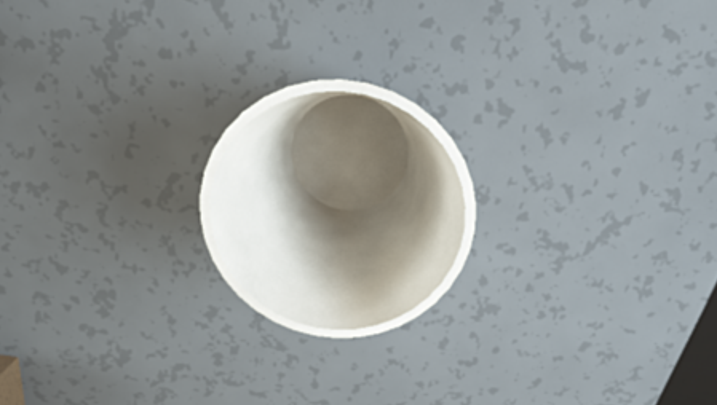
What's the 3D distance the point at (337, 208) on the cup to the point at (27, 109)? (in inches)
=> around 6 inches
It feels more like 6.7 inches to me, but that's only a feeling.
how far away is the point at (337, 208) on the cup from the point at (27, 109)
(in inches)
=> around 6 inches
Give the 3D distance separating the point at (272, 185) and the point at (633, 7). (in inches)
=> around 6.9 inches
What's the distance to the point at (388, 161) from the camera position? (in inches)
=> around 10.1 inches
